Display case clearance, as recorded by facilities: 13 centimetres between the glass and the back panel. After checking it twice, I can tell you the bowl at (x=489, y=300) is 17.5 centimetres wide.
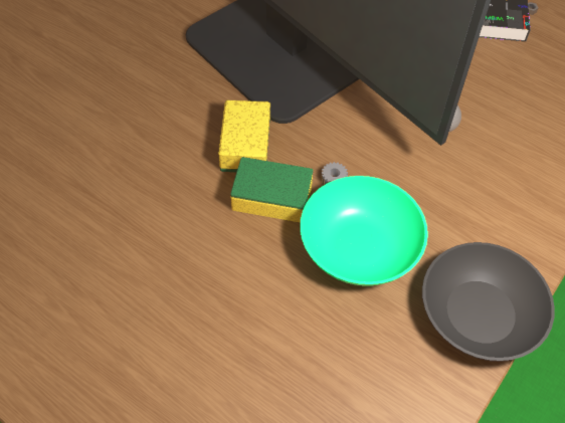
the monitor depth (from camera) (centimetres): 107.1
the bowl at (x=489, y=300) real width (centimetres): 17.5
